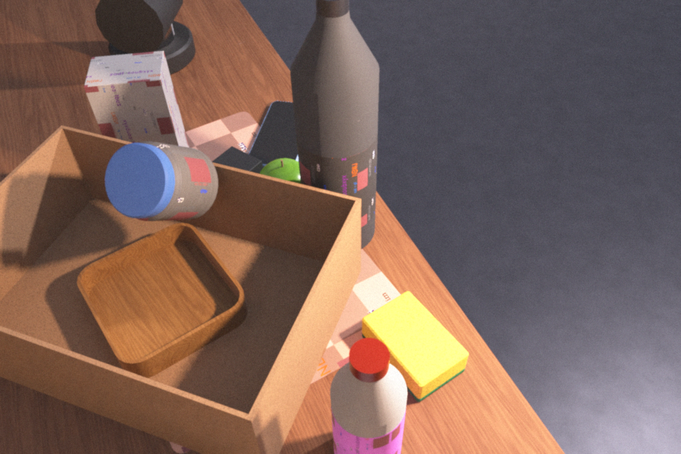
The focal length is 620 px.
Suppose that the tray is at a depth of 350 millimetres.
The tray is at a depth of 350 millimetres.
